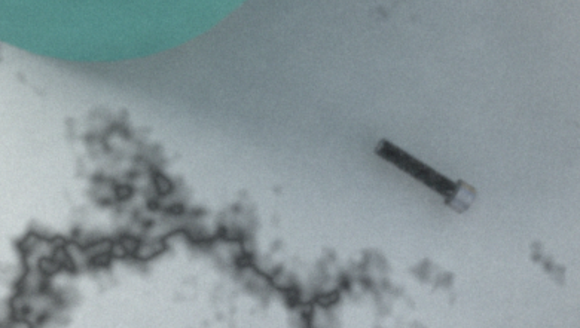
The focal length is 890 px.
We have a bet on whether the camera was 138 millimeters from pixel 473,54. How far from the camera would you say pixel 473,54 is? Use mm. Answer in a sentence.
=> Measured from the camera, pixel 473,54 is 144 millimeters away.
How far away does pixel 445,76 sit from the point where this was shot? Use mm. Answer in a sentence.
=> The distance between the lens and pixel 445,76 is 143 millimeters.
